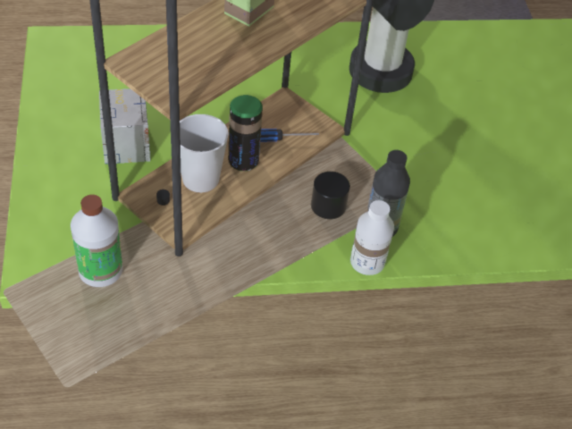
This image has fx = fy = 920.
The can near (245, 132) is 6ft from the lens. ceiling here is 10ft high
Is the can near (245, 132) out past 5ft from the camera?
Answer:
Yep.
